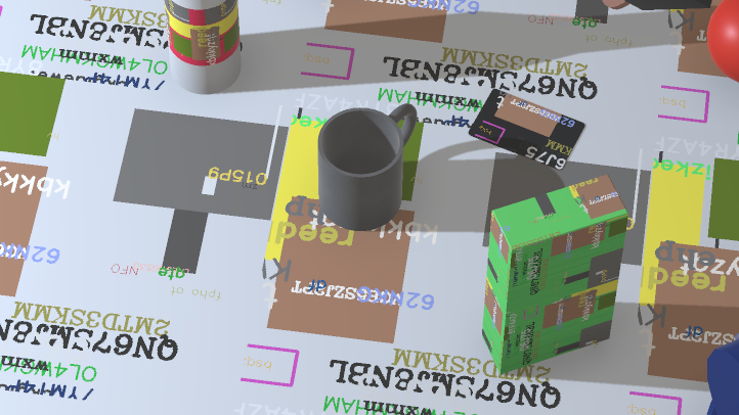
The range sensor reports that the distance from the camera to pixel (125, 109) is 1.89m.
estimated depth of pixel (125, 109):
1.89m
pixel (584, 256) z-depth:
1.68m
